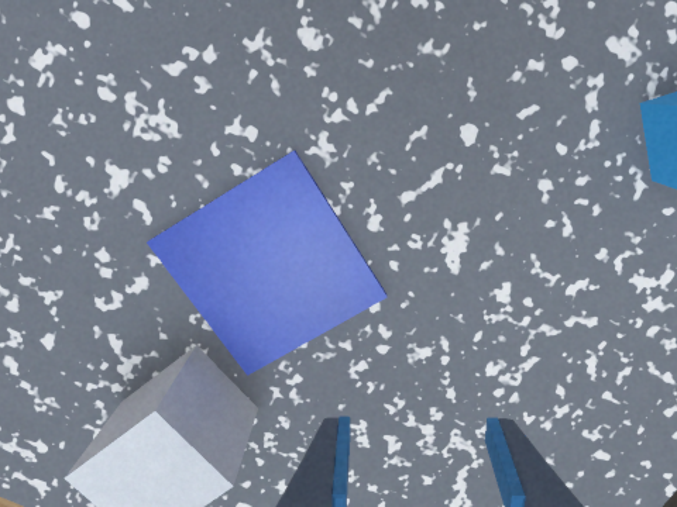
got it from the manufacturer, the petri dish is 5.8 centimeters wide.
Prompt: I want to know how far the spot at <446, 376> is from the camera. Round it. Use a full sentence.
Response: Seen from the camera, the spot at <446, 376> lies at a depth of 27 centimeters.

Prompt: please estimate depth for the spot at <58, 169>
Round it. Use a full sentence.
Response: The camera sees the spot at <58, 169> at a depth of 24 centimeters.

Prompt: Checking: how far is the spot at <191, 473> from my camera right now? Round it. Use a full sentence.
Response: The distance between the lens and the spot at <191, 473> is 22 centimeters.

